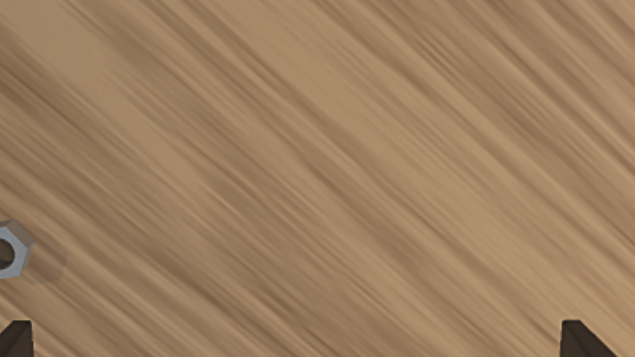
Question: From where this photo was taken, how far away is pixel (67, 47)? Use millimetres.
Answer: It's 254 millimetres away.

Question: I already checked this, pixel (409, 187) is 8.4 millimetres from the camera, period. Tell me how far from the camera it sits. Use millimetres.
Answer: It looks closer to 268 millimetres, so I'd double-check that 8.4 millimetres.

